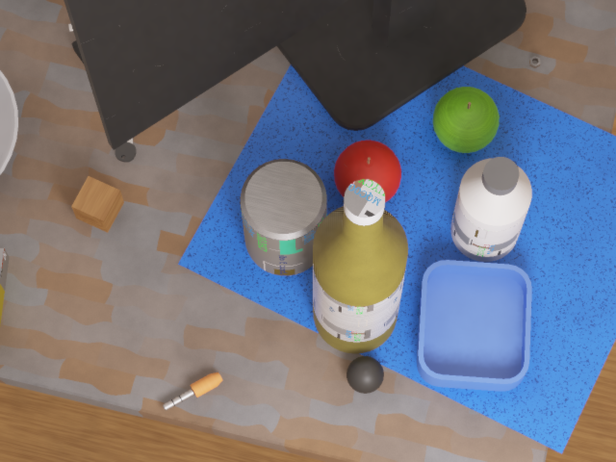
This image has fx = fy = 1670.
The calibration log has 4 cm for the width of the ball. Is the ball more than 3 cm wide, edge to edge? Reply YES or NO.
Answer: YES
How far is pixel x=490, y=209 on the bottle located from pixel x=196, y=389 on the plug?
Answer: 38 cm
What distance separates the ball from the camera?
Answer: 182 cm
